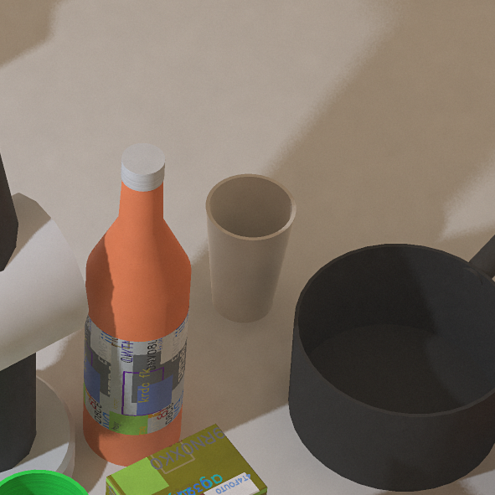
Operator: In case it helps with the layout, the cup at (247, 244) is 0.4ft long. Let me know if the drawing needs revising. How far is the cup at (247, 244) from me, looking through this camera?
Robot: Depth: 6.3ft.
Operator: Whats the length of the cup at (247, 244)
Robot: Using the given value, 0.4ft.
